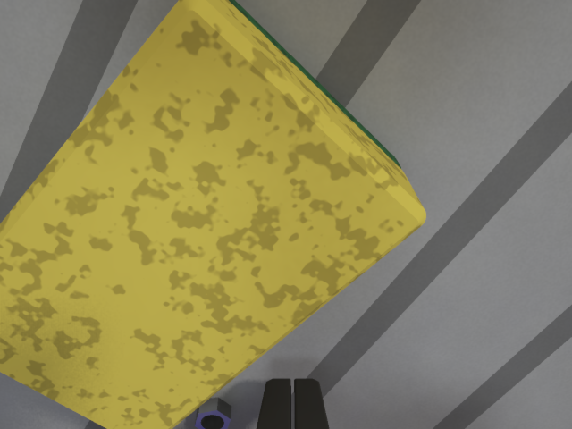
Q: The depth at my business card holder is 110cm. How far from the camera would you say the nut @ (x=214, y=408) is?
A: 14.9cm
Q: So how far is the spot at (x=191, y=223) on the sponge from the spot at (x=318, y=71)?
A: 4.2cm
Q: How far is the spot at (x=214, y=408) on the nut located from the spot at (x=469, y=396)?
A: 7.7cm
